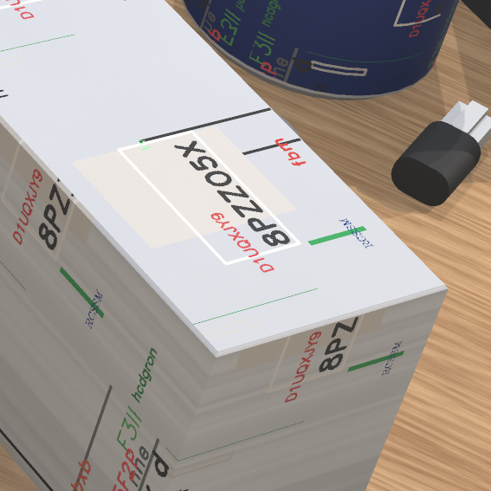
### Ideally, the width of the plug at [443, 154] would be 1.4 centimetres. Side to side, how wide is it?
approximately 1.6 centimetres

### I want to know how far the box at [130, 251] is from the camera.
approximately 85 centimetres

